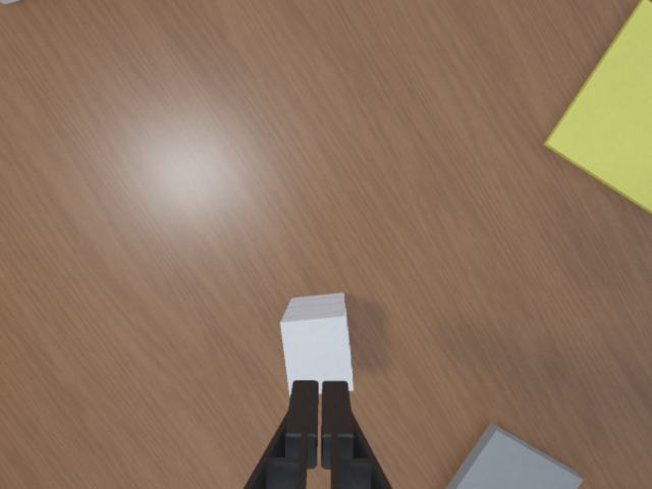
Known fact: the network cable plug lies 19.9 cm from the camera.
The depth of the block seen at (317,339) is 20.6 cm.
